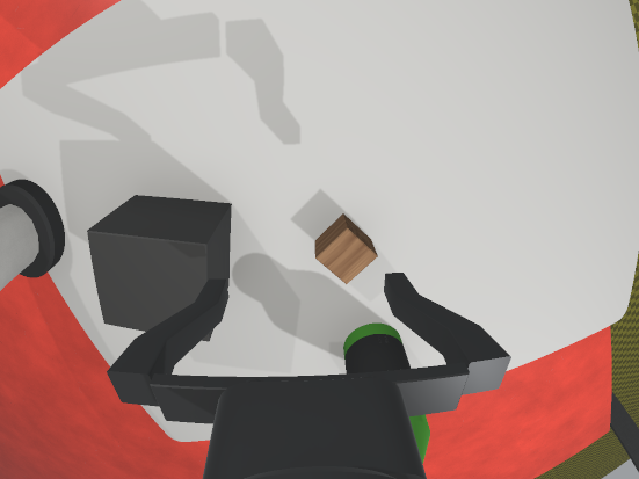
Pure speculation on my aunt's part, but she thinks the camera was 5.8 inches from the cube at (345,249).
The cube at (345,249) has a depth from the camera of 9.2 inches.
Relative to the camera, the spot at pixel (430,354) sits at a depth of 12.4 inches.
